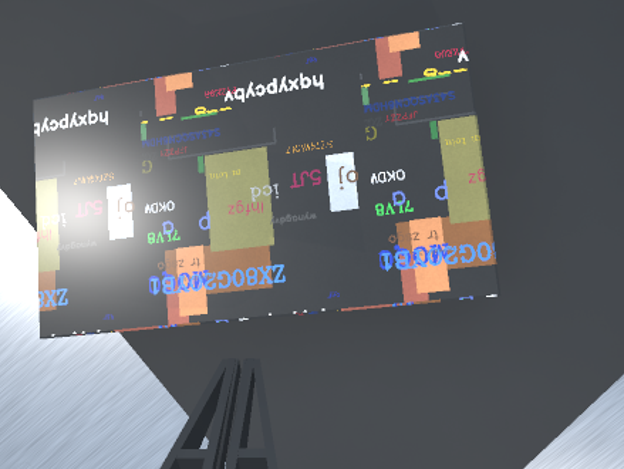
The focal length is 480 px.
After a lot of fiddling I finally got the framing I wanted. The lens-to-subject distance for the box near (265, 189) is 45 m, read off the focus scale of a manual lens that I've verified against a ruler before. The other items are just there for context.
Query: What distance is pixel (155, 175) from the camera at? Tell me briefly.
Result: Somewhere near 0.176 m.
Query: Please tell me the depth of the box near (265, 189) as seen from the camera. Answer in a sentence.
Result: 45 m can't be right. It looks like about 0.167 m.
